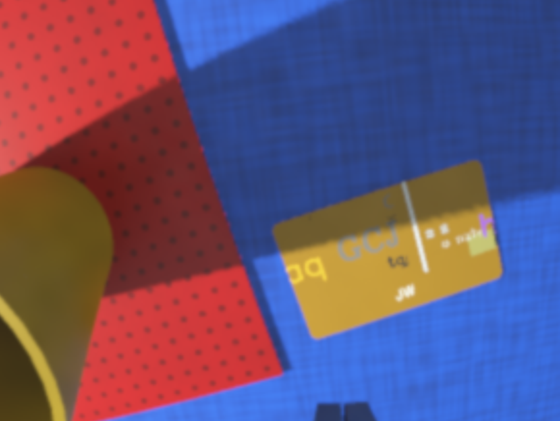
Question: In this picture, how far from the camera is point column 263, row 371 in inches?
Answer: ~9 inches.

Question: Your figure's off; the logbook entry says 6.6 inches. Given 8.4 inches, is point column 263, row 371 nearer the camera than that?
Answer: Yes.

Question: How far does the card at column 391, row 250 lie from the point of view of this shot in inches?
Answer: ~6.2 inches.

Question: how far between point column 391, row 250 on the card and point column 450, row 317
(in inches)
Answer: ~1.3 inches.

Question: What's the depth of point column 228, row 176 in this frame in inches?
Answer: ~5.9 inches.

